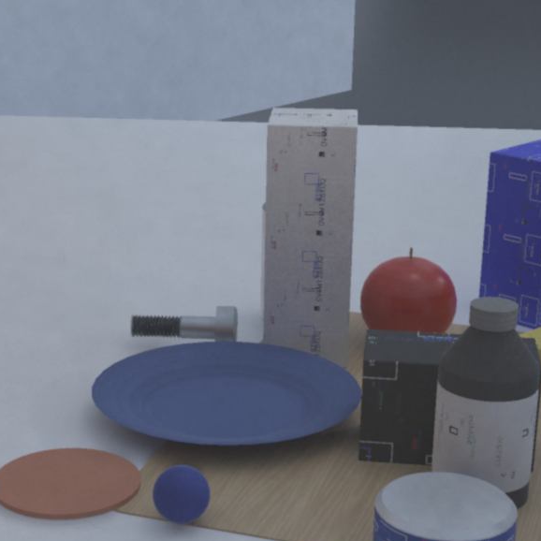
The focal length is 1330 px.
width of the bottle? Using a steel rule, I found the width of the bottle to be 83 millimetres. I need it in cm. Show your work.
Real size ≈ 8.3 cm (your figure)
There's nothing to calculate: the width is 8.3 cm.
